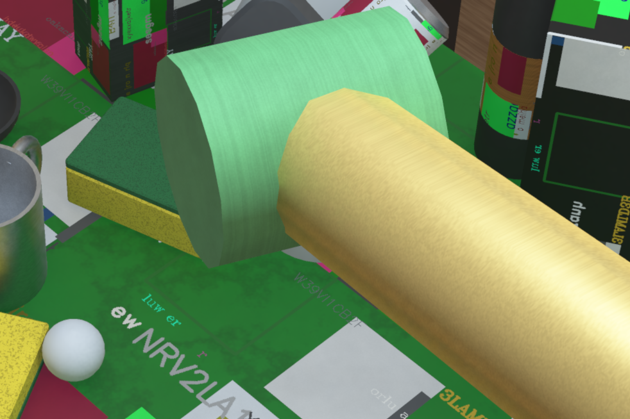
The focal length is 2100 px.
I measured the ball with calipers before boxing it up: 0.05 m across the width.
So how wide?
0.05 m
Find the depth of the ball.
approximately 1.7 m
